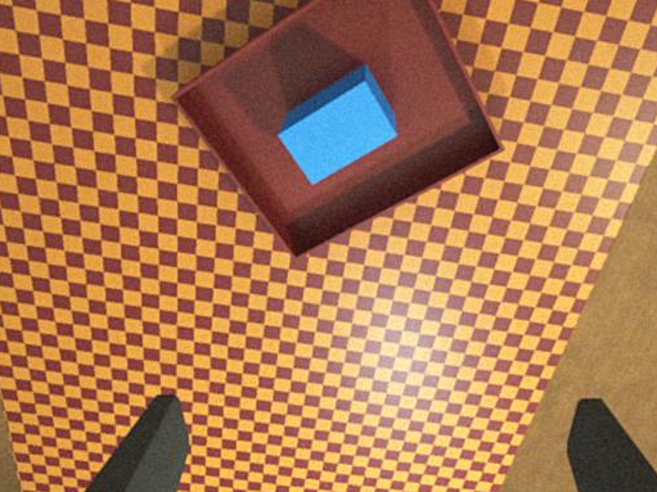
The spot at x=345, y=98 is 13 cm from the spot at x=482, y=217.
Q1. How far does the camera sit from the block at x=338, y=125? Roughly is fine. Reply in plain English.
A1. The distance from the camera to the block at x=338, y=125 is 30 cm.

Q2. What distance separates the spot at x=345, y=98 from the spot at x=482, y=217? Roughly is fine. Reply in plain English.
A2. Straight-line distance, the spot at x=345, y=98 to the spot at x=482, y=217: 13 cm.

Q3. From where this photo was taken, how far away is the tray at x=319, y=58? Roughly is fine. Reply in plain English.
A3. The depth of the tray at x=319, y=58 is 32 cm.

